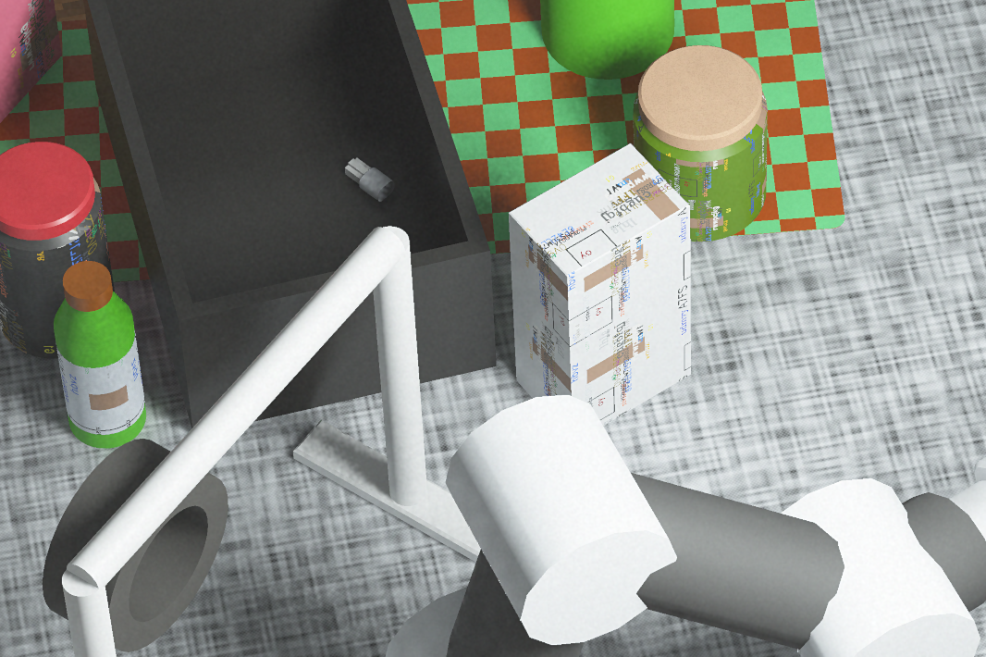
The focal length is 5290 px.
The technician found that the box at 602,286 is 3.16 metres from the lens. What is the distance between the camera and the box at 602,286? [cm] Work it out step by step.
Depth ≈ 316.0 cm (from the question)
Answer: 316.0 cm
